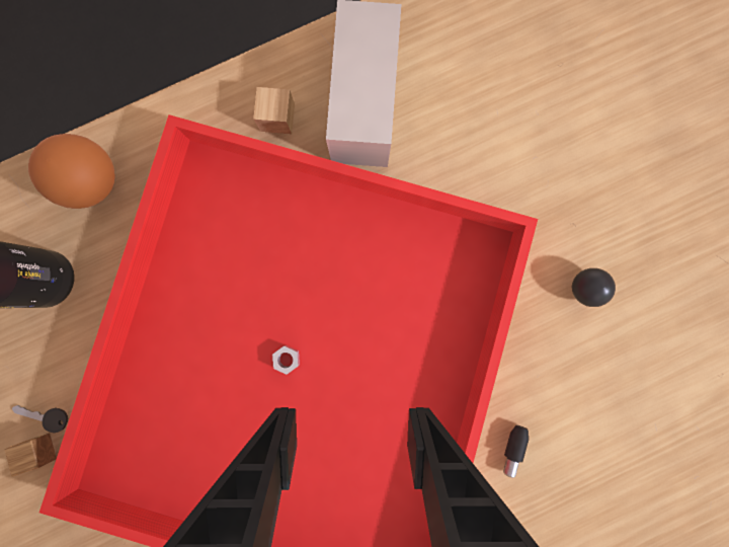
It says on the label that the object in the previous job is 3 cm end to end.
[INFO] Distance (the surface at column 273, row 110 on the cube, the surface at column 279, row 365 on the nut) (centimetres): 20
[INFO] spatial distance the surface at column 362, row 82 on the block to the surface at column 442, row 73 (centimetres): 9
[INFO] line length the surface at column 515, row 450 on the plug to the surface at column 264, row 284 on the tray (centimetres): 24
